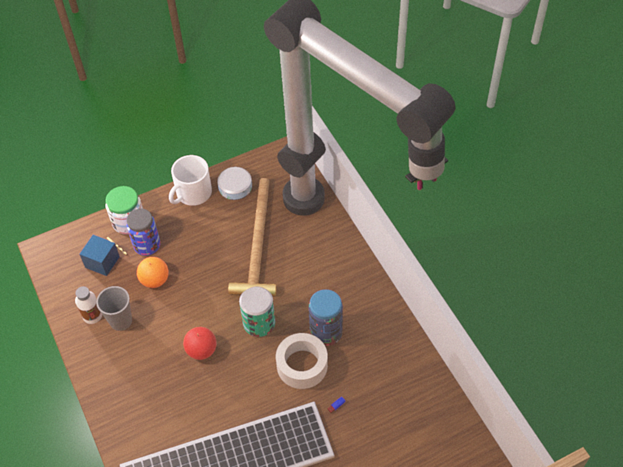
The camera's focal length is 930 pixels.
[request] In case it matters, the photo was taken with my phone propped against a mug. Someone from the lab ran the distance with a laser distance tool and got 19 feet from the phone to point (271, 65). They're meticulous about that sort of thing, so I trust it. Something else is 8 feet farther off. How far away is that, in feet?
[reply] 27 feet
